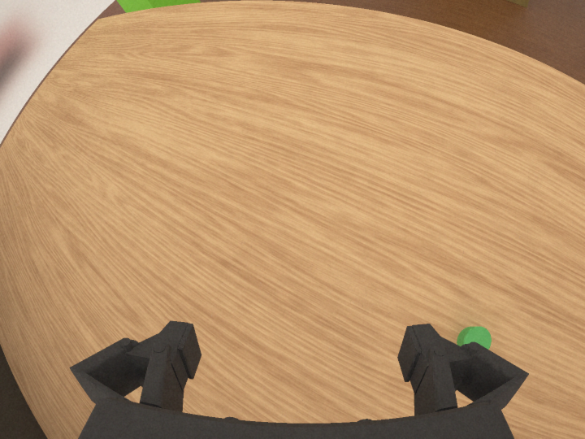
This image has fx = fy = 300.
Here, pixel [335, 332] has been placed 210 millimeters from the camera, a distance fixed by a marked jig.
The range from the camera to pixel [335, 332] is 210 millimeters.
